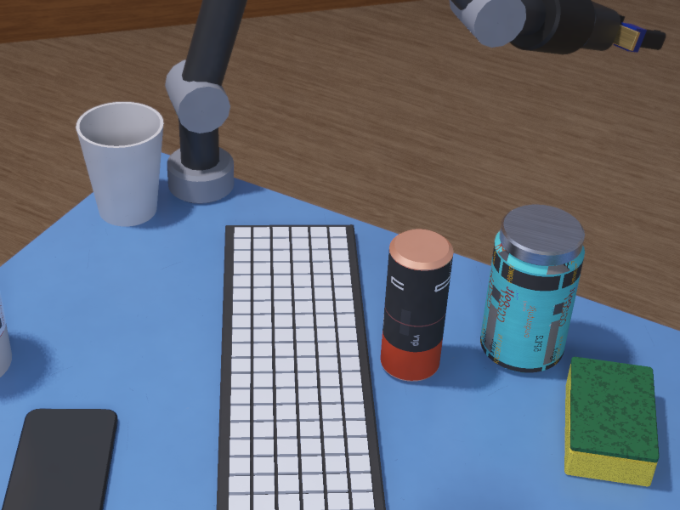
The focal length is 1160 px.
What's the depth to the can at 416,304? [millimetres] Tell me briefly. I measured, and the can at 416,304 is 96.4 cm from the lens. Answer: The can at 416,304 is at a depth of 964 millimetres.
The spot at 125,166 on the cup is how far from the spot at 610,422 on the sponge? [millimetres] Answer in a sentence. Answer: Between the spot at 610,422 on the sponge and the spot at 125,166 on the cup, the distance is 515 millimetres.
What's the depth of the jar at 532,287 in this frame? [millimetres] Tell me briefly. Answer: The depth at the jar at 532,287 is 971 millimetres.
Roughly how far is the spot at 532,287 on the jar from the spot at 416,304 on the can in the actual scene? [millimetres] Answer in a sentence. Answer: Between the spot at 532,287 on the jar and the spot at 416,304 on the can, the distance is 99 millimetres.
